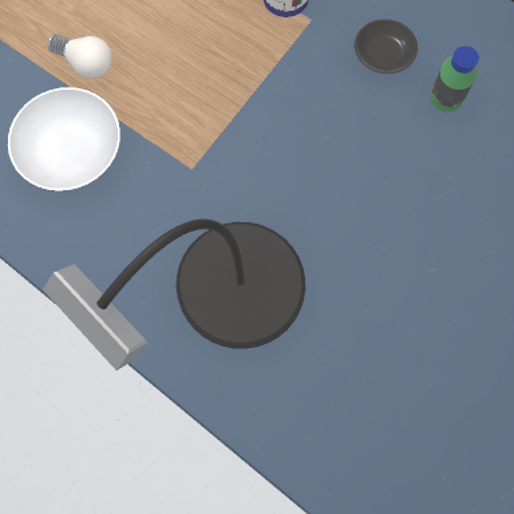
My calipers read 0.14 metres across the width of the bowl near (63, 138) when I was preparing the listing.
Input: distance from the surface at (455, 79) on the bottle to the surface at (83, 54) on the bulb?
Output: Straight line: 0.46 metres.
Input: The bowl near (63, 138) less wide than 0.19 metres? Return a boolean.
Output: true
